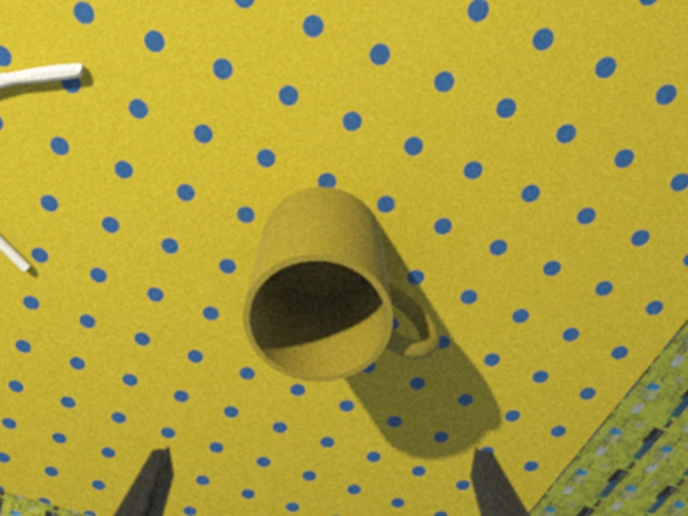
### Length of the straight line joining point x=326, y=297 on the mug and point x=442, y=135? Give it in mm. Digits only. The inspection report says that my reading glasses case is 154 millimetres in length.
112

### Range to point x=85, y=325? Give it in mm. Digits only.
382

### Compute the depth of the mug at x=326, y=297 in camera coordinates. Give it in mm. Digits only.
366

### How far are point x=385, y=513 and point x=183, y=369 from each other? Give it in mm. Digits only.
189

